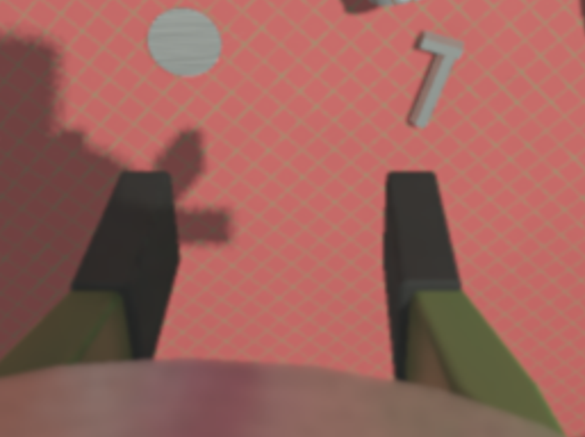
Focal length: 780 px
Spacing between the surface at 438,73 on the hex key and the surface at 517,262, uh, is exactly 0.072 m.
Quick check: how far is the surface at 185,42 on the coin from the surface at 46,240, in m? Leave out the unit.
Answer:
0.078
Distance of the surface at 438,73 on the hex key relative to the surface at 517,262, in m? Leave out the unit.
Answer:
0.072
